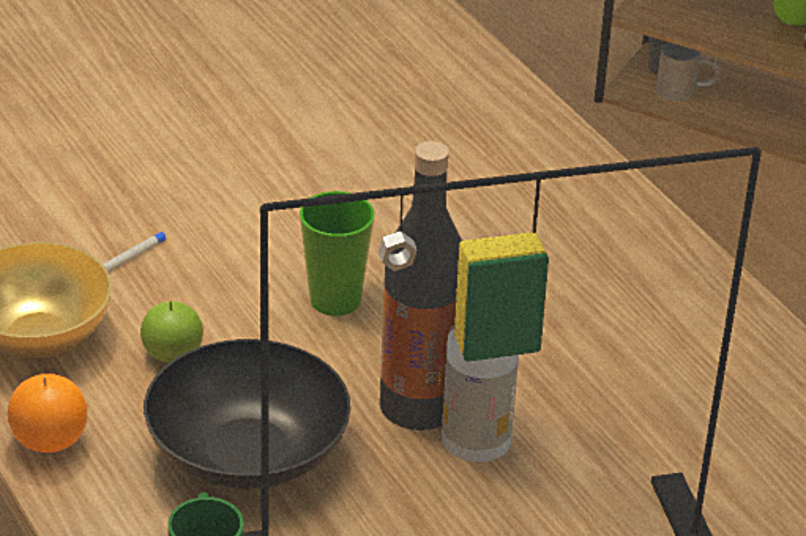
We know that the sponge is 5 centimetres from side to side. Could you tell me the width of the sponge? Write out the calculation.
Real size = 5.0 cm (from the question)
Answer: 5.0 cm
